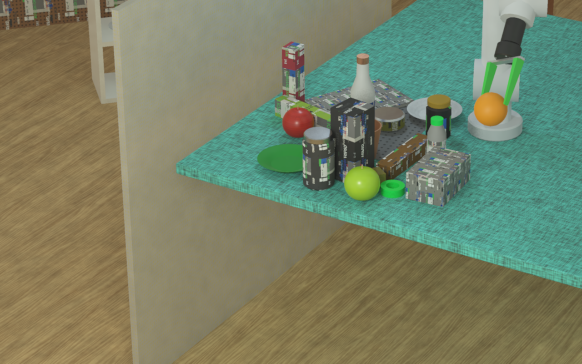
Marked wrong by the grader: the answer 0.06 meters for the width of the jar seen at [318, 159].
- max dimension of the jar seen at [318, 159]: 0.15 meters.
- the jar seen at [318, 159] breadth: 0.07 meters.
